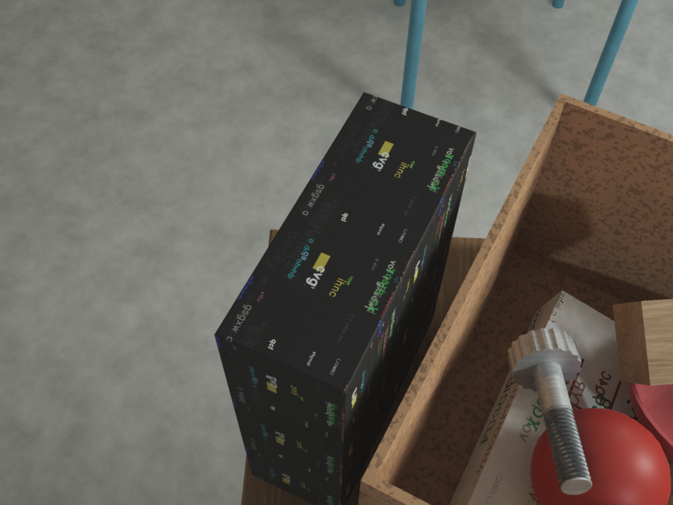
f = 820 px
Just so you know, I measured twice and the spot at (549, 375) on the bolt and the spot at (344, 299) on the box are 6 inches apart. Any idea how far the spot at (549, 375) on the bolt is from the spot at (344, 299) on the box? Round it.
6 inches
